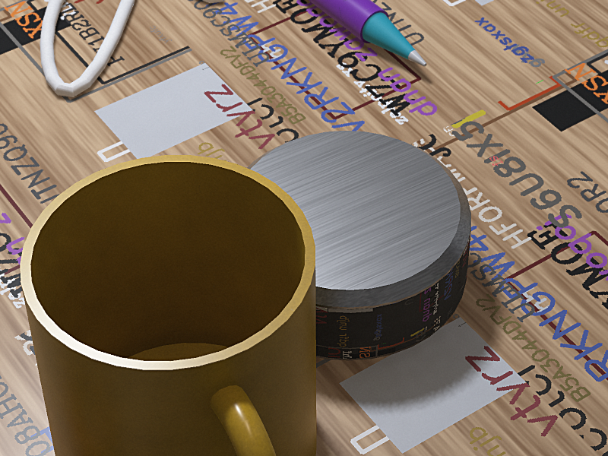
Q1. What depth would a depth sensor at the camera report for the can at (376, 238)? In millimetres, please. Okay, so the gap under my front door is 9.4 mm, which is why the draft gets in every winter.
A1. It's about 542 mm away.

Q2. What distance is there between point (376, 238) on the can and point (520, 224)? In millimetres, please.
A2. approx 77 mm

